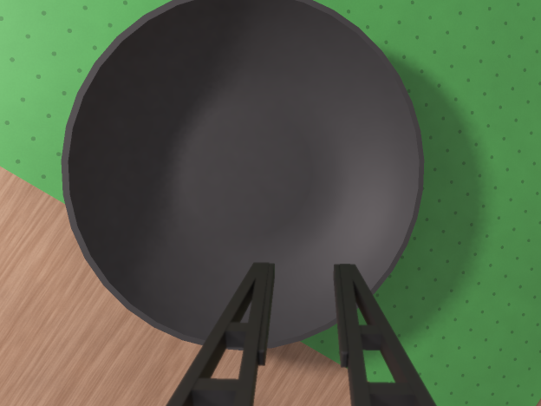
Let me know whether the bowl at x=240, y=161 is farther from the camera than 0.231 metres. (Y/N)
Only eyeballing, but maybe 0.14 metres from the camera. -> Y
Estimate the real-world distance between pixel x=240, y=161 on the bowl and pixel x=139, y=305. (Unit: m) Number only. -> 0.095
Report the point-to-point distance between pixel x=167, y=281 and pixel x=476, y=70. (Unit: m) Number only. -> 0.227
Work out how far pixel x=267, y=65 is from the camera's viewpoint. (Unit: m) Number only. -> 0.266
